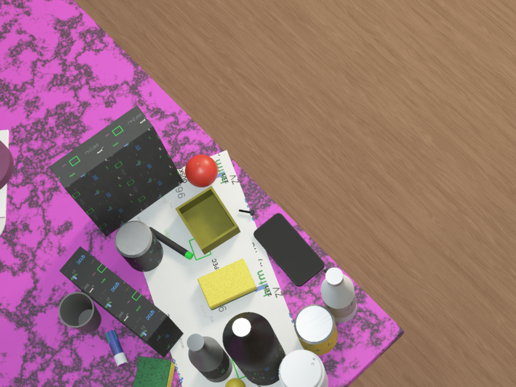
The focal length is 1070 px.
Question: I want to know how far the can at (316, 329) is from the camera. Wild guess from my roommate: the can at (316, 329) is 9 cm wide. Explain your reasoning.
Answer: Real size ~ 7.1 cm
Edge pixels: (297, 336), (334, 323)
Size in pixels = sqrt((334 - 297)**2 + (336 - 323)**2) = 39 px
Distance from the camera = focal length * real size / size in pixels = 1070 * 7.1 / 39 = 194.8 cm
